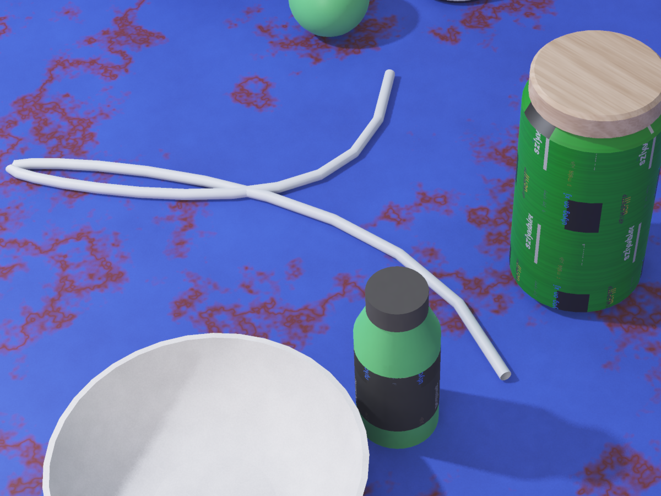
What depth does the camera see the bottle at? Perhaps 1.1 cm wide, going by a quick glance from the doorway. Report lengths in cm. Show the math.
Physical span ~ 4.2 cm
Edge pixels: (354, 357), (440, 357)
Span in pixels = 440 - 354 = 86 px
Focal length ~ 1480 px
Depth = focal length * physical span / span in pixels = 1480 * 4.2 / 86 = 72.3 cm
